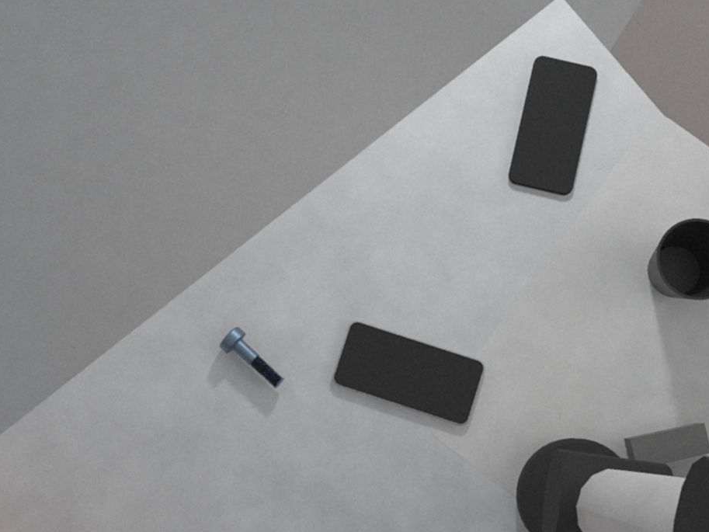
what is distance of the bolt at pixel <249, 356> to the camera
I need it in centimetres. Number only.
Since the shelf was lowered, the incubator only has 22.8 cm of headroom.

124

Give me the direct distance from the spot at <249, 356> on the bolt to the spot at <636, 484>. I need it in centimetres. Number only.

51.2

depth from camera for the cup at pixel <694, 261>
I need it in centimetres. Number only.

126.6

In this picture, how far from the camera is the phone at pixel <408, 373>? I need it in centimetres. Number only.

125

